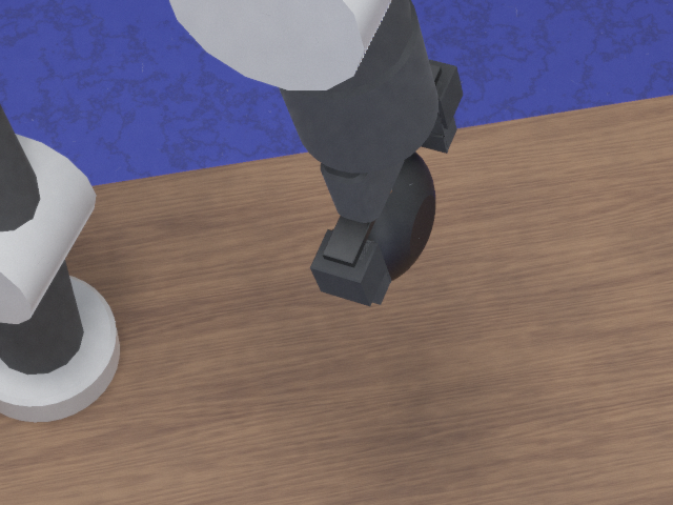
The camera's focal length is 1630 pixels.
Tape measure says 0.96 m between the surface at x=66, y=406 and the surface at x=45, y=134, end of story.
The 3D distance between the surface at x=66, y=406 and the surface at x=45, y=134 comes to 0.96 m.
